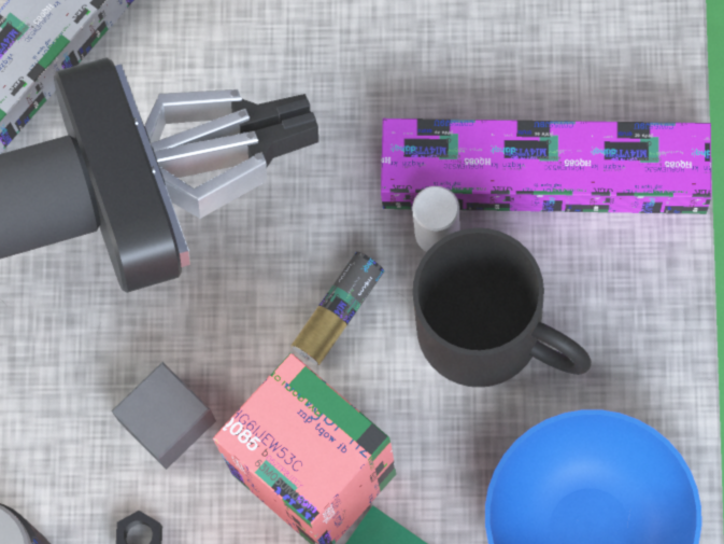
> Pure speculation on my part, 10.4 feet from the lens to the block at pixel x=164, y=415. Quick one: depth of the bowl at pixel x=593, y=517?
The depth is 5 feet.
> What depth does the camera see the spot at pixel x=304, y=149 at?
It's 5.2 feet away.
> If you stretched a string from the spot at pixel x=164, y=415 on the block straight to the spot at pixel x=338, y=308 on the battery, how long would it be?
Looks like 0.4 feet.
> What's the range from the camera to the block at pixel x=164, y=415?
5 feet.
